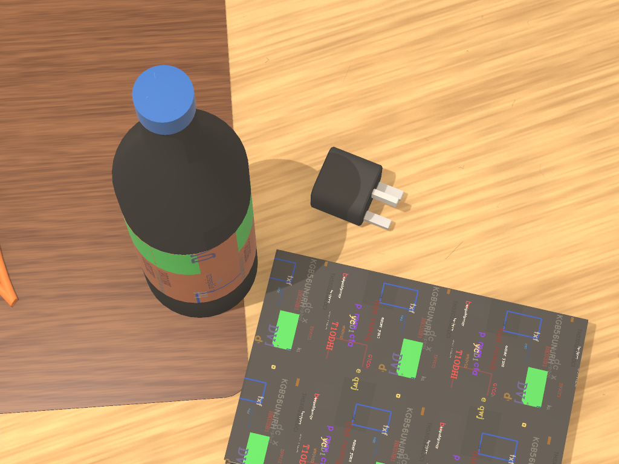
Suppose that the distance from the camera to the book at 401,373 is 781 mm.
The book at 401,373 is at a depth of 781 mm.
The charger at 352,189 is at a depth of 794 mm.
